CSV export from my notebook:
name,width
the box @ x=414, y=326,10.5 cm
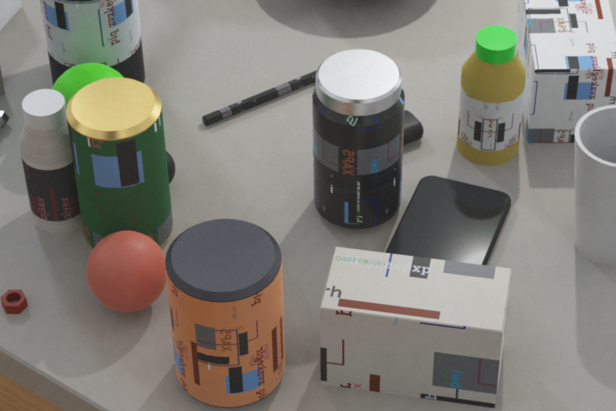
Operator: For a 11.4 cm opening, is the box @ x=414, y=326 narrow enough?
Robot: Yes.
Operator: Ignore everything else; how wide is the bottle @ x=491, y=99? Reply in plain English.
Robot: 4.2 cm wide.
